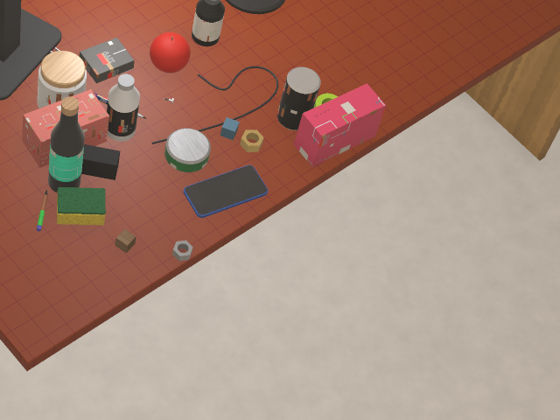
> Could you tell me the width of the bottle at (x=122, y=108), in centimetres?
About 5 centimeters across.
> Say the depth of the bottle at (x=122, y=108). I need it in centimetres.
About 266 centimeters from the camera.
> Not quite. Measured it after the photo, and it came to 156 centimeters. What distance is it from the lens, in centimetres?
It's 156 centimeters away.
